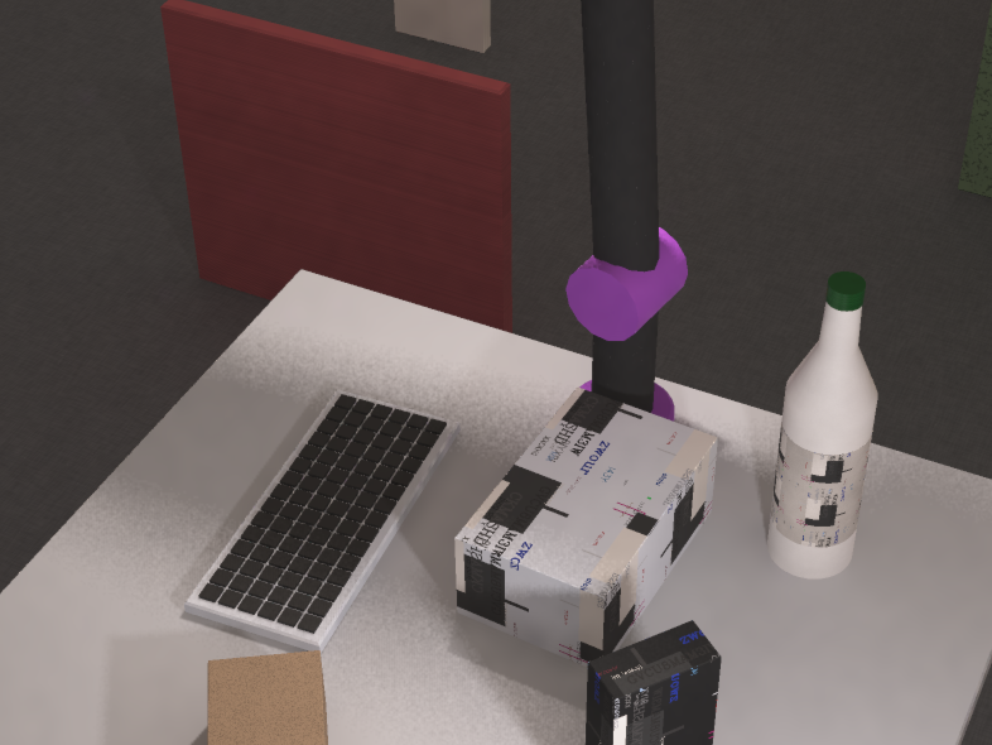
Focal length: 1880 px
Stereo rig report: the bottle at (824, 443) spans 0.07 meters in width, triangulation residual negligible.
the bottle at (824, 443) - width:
0.07 meters.
